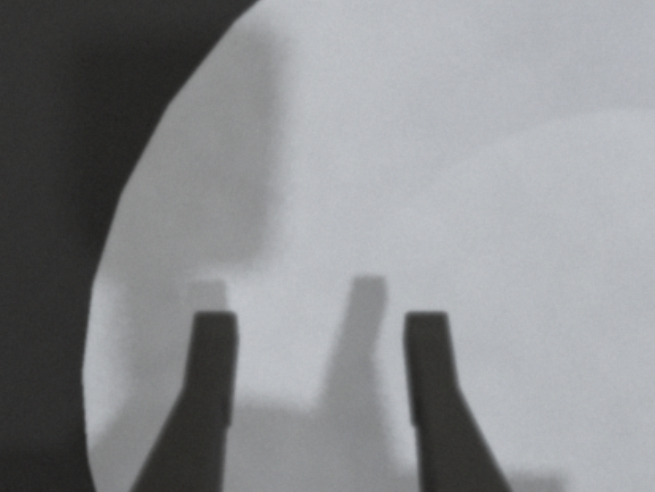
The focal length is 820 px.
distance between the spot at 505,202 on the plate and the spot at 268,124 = 4.6 centimetres
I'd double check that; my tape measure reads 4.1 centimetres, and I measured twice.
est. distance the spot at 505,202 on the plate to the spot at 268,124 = 4.1 centimetres
